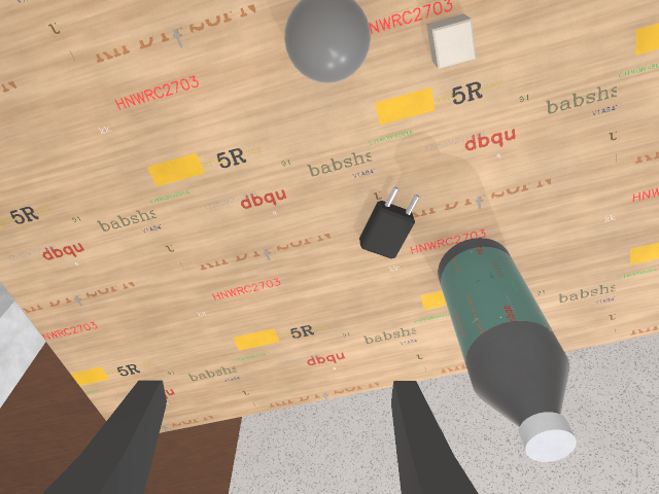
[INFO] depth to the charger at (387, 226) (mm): 425
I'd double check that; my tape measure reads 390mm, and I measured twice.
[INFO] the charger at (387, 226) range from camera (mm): 390
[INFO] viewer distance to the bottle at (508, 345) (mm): 314
